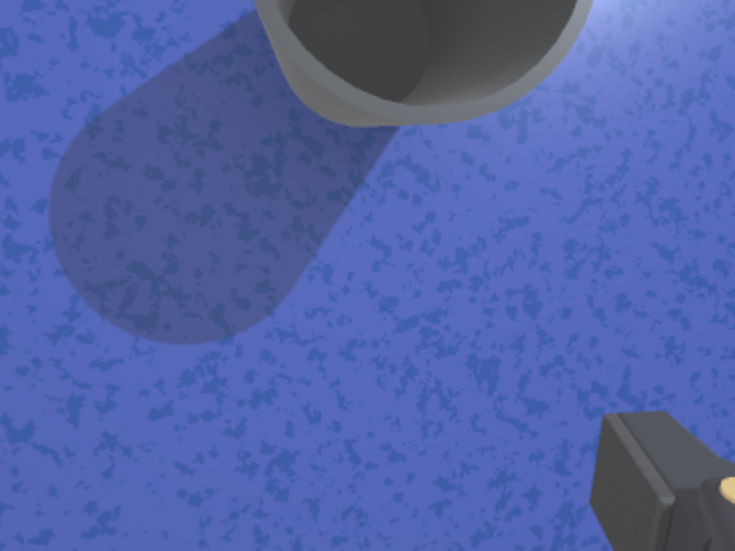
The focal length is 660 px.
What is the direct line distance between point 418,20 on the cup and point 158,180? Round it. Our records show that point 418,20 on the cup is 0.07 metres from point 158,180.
0.07 metres
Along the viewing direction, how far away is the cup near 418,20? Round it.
0.16 metres
